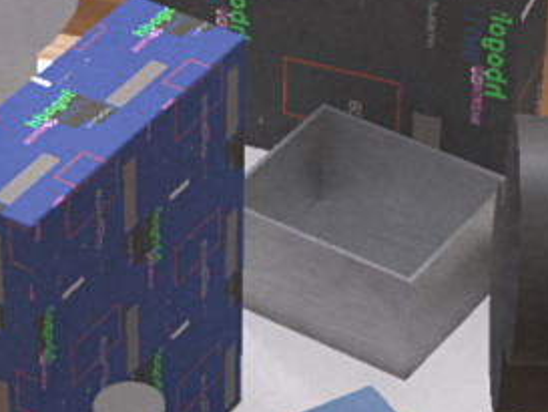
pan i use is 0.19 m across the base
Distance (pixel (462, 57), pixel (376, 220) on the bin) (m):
0.1
